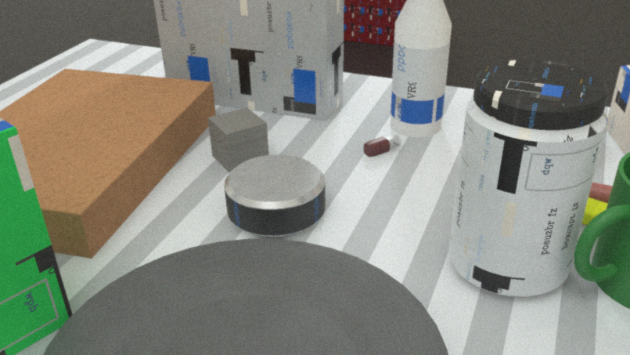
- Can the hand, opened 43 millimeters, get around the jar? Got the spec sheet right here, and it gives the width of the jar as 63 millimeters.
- No
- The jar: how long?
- 121 millimeters
